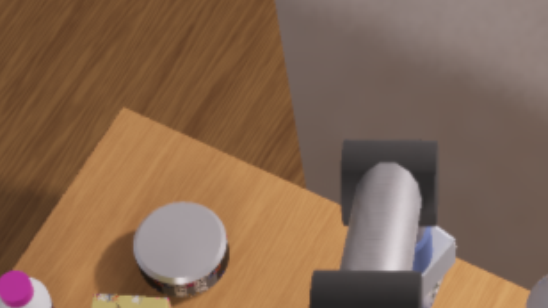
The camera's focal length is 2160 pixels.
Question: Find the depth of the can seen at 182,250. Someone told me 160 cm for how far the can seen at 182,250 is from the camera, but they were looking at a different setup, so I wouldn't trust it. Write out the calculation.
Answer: True size ≈ 8.3 cm
Edges: (137, 264), (225, 234)
Size in the image = sqrt((225 - 137)^2 + (264 - 234)^2) = 93 px
Distance from the camera = focal length * true size / size in the image = 2160 * 8.3 / 93 = 192.8 cm
